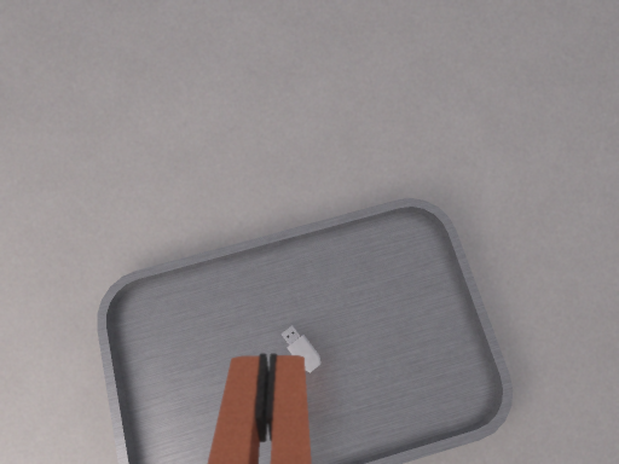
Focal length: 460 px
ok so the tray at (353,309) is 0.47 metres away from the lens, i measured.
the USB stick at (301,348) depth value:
0.452 metres.
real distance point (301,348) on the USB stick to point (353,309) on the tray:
0.066 metres.
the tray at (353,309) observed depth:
0.47 metres.
